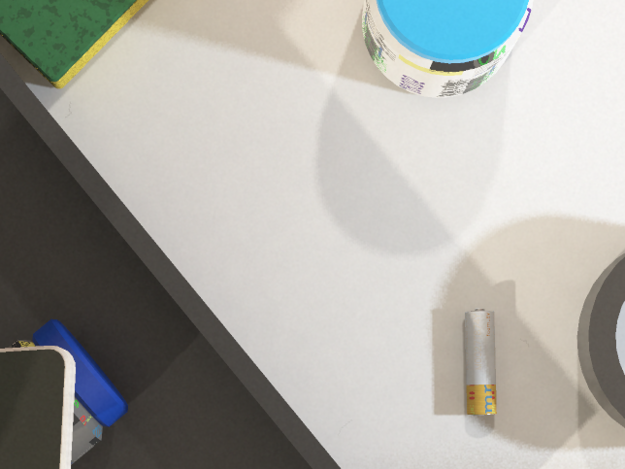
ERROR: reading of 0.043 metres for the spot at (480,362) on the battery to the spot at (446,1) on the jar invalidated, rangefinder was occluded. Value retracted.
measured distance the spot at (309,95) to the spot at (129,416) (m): 0.179
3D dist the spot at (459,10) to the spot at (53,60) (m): 0.207
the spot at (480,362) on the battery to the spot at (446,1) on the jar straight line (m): 0.192
